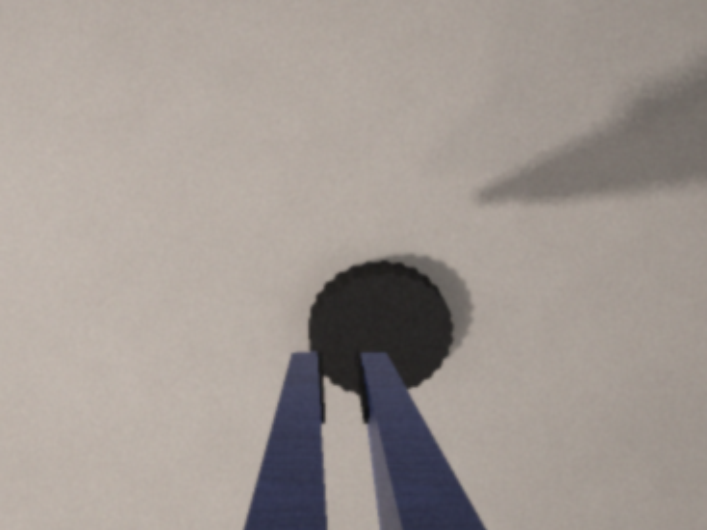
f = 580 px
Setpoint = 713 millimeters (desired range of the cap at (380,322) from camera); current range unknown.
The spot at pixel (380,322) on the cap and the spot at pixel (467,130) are 78 millimeters apart.
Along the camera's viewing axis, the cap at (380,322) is 231 millimeters out.
